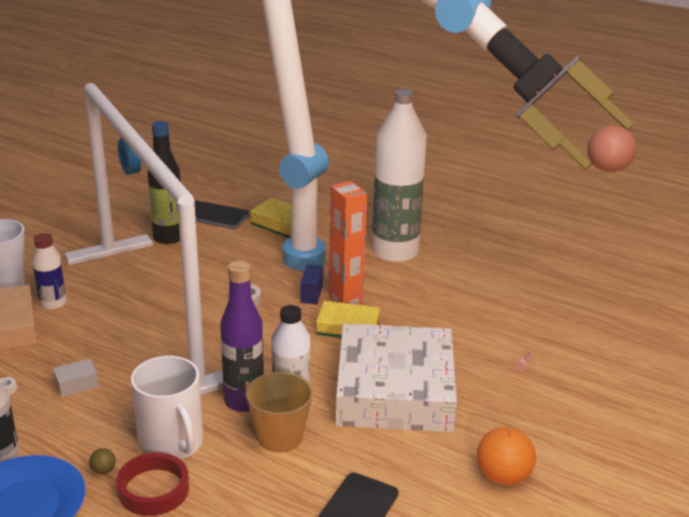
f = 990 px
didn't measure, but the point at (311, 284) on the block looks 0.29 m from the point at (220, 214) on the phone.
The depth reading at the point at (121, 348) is 1.57 m.
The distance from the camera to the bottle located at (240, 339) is 1.38 m.
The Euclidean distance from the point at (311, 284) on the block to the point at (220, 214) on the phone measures 0.36 m.
